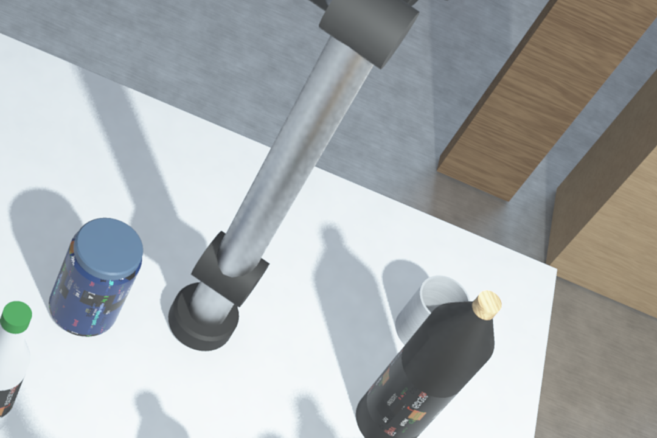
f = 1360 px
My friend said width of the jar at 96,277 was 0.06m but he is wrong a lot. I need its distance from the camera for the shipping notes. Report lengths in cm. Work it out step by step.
Actual size ≈ 8.4 cm
Opposite edges: (62, 264), (129, 290)
Apparent size = √((129 − 62)² + (290 − 264)²) = 72 px
Distance from the camera = focal length × actual size / apparent size = 1360 × 8.4 / 72 = 158.7 cm
